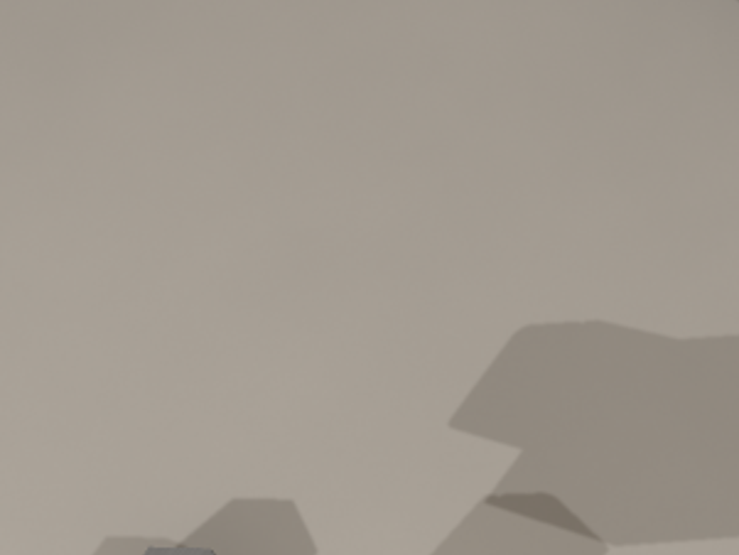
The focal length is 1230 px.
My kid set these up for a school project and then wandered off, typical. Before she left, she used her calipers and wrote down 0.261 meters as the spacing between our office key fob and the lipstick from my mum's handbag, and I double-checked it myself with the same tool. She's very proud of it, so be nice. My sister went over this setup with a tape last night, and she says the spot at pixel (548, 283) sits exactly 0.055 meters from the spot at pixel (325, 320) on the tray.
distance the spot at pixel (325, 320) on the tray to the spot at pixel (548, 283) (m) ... 0.055
